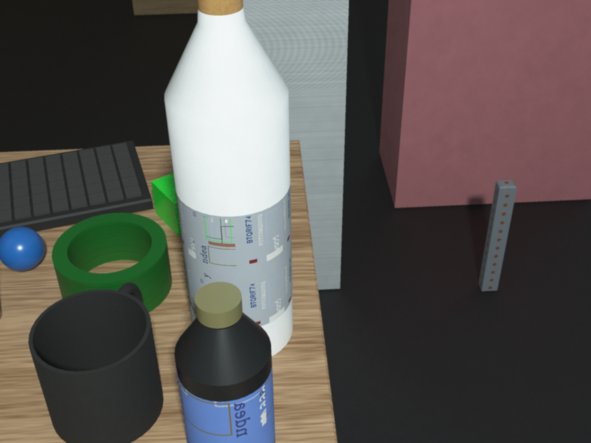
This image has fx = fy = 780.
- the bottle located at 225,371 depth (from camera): 19.8 in
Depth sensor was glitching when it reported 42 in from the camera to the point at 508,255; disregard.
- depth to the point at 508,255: 85.3 in
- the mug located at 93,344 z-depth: 25.2 in
